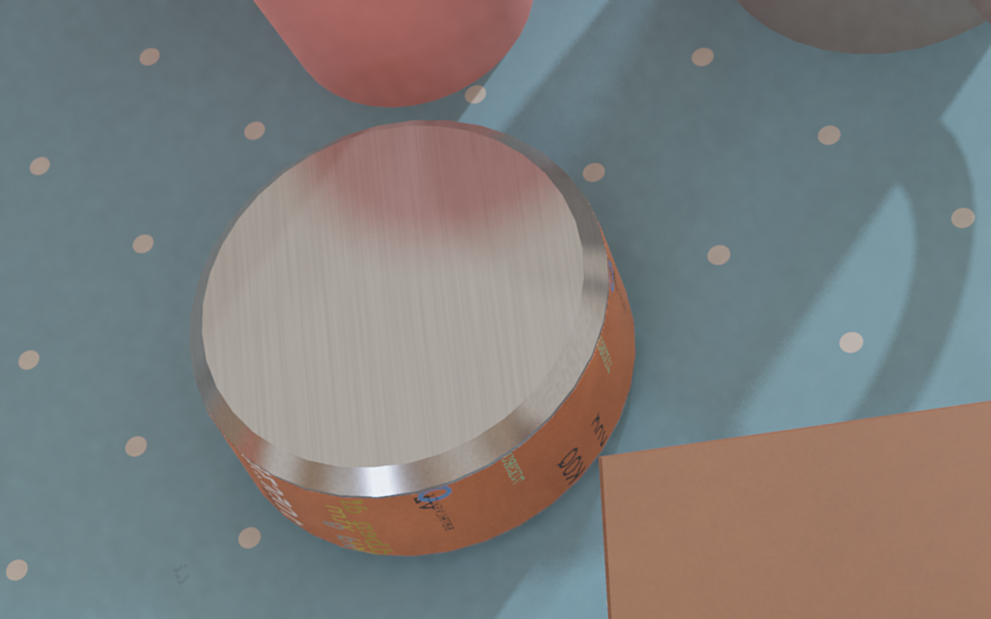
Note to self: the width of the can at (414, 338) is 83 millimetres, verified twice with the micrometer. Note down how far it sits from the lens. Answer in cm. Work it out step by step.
Physical size = 8.3 cm (from the question)
Edge pixels: (236, 455), (597, 221)
Size in pixels = √((597 - 236)² + (455 - 221)²) = 430 px
Focal length ≈ 3010 px
Depth = focal length · physical size / size in pixels = 3010 · 8.3 / 430 = 58.1 cm
